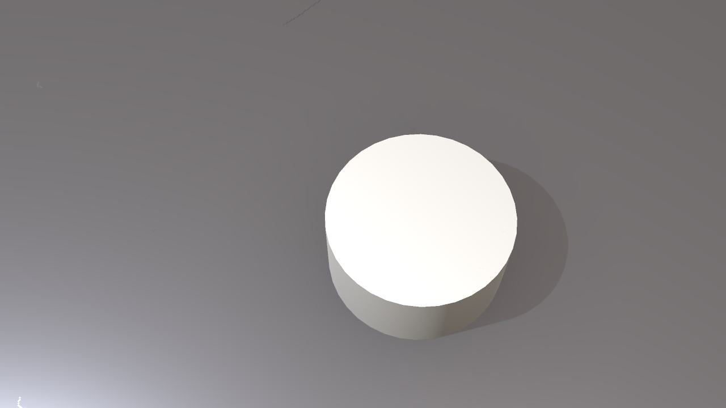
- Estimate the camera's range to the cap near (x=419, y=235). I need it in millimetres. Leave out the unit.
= 235
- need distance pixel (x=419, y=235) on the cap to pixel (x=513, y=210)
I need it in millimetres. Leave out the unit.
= 27
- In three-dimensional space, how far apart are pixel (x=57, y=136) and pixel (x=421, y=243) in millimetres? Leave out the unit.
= 129
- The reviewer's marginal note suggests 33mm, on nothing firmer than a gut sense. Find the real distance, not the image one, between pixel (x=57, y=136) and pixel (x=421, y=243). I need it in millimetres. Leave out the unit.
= 129
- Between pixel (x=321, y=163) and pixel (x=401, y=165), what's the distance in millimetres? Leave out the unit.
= 40
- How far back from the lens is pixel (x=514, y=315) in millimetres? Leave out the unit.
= 253
